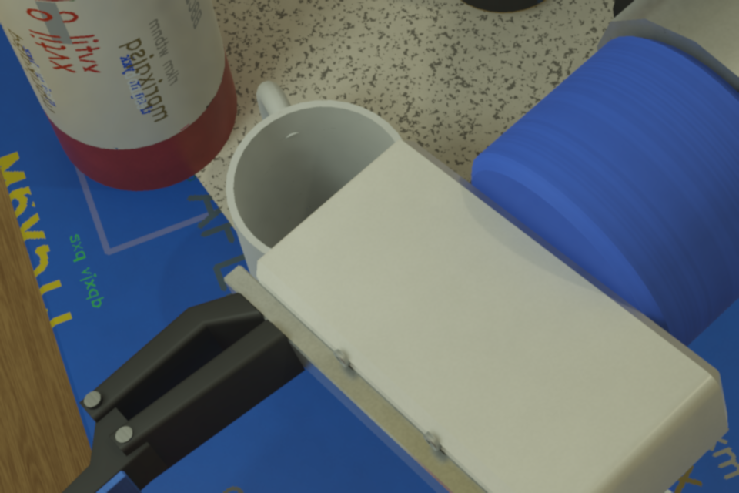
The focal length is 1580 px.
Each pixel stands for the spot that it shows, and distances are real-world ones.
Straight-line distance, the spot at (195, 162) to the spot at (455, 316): 38 cm.
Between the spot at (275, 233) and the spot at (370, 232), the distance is 31 cm.
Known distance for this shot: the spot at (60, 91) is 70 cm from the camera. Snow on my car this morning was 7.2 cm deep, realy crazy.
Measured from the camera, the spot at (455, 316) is 39 cm away.
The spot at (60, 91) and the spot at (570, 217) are 38 cm apart.
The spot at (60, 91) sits 70 cm from the camera.
